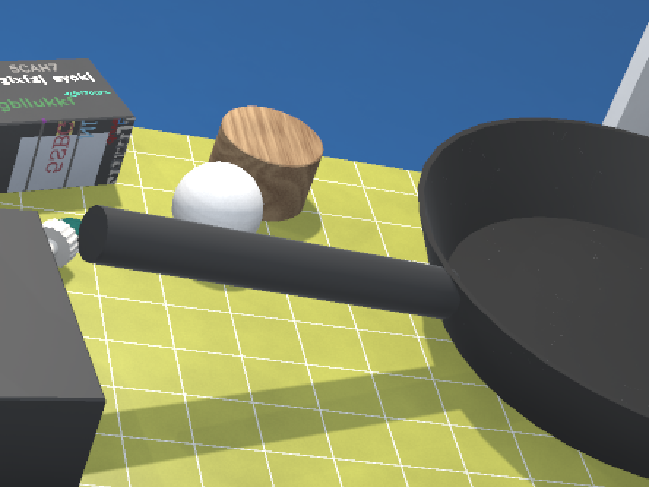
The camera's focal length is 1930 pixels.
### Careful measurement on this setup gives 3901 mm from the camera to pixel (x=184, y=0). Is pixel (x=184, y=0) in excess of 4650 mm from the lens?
no

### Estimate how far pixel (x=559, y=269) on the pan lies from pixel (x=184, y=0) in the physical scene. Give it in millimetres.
2735

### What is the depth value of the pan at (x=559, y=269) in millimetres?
1249

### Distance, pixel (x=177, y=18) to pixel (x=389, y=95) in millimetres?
449

